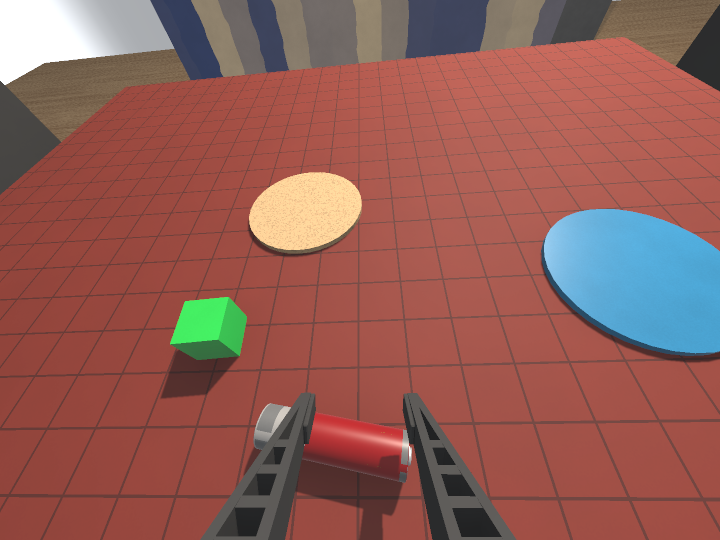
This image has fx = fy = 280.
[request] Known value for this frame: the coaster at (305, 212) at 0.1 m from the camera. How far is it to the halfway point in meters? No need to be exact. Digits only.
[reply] 0.05
